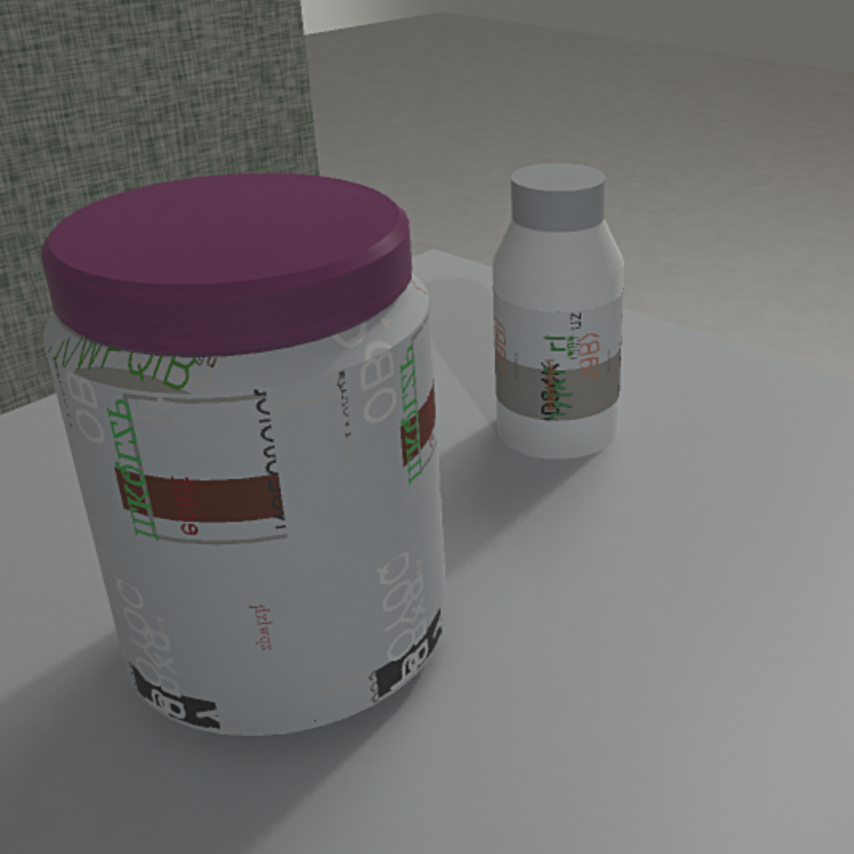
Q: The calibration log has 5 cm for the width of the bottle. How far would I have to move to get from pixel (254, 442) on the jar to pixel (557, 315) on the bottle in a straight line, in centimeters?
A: 17.6 cm
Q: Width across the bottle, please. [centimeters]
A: 5 cm
